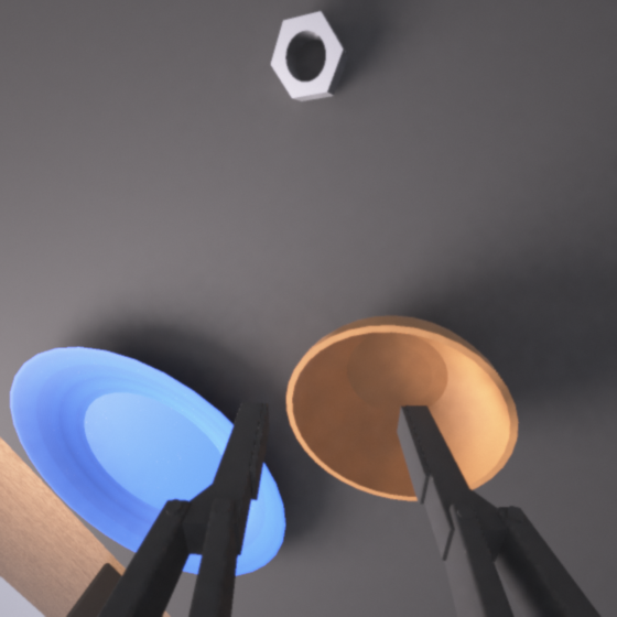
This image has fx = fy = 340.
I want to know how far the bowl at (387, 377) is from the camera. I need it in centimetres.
19.8 centimetres
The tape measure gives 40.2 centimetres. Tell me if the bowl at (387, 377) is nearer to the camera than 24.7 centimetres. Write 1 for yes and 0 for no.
0
